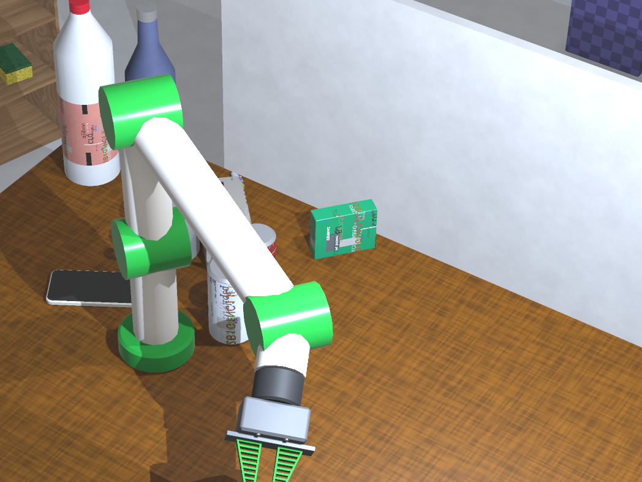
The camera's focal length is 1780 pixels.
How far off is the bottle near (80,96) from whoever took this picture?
About 2.64 m
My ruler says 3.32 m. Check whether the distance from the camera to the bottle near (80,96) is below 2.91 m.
No
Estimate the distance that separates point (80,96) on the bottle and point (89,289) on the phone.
About 0.37 m
